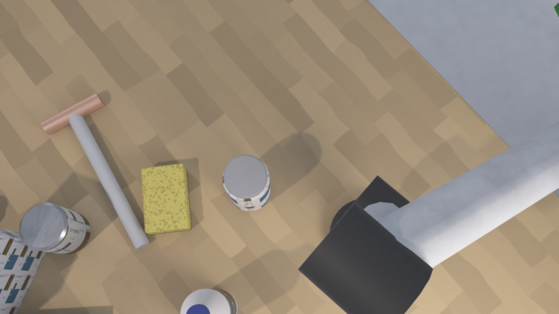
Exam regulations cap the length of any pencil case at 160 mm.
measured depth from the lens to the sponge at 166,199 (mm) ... 886
